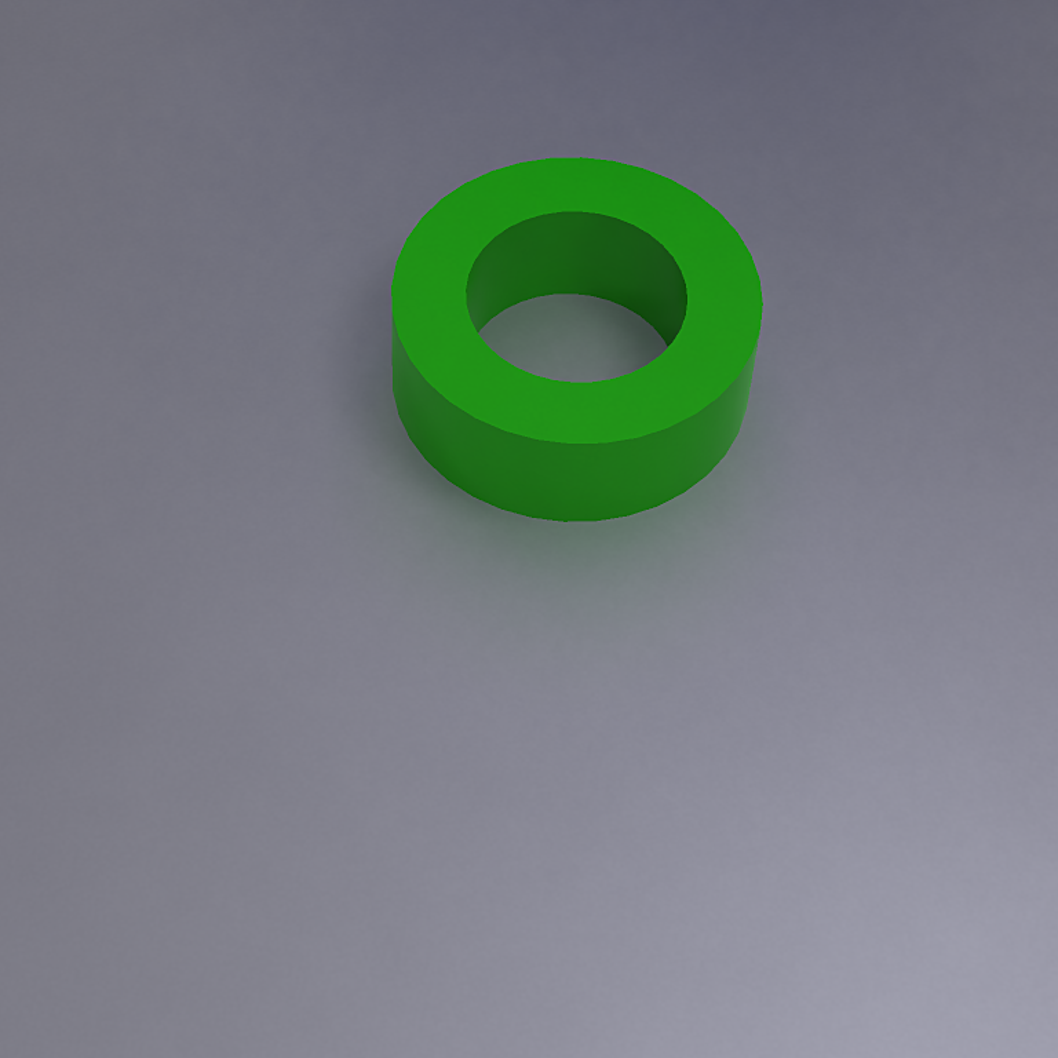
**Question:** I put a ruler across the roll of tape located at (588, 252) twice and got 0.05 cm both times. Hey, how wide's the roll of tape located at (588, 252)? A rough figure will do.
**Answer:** I think there's been a mix-up: it looks like 0.05 meters, not 0.05 cm.

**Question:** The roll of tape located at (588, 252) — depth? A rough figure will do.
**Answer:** 0.4 meters

